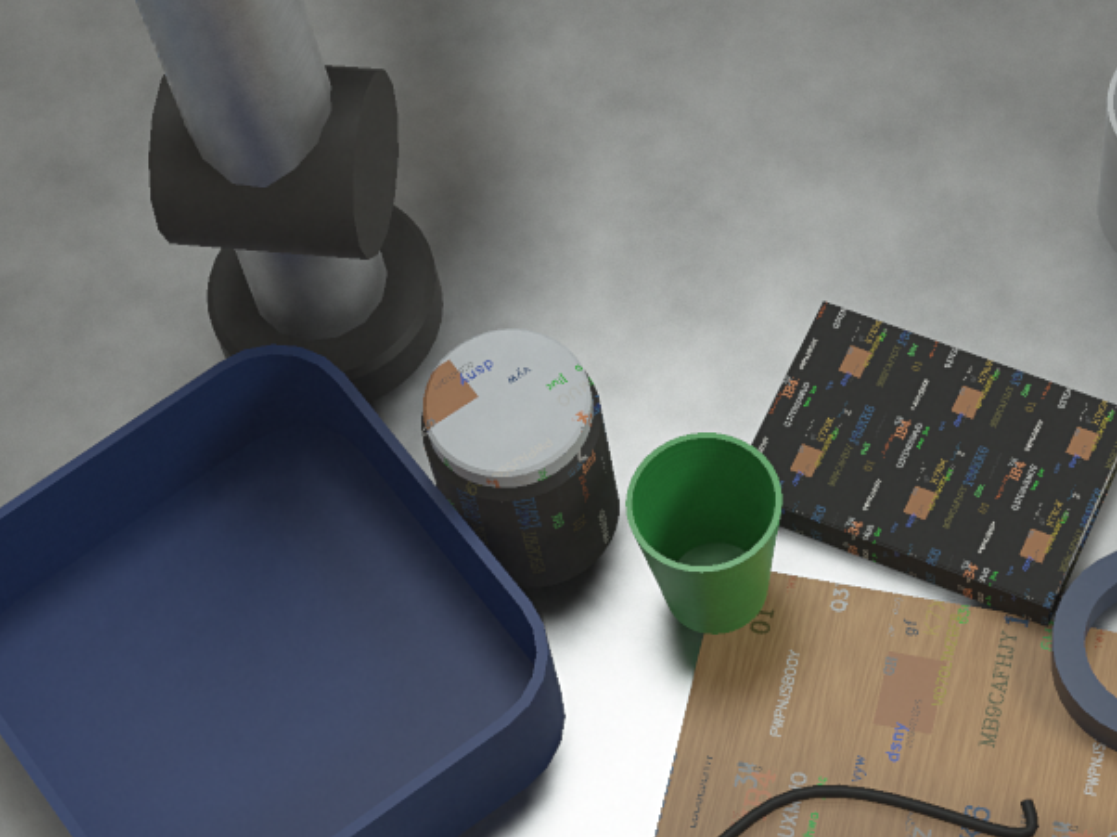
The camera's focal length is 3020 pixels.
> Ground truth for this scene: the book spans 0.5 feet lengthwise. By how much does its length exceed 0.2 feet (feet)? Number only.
0.3
